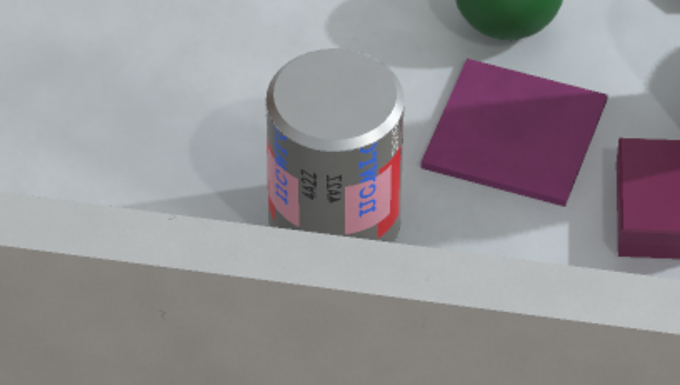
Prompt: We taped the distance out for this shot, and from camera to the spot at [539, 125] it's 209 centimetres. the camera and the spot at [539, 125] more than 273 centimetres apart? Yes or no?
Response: No.

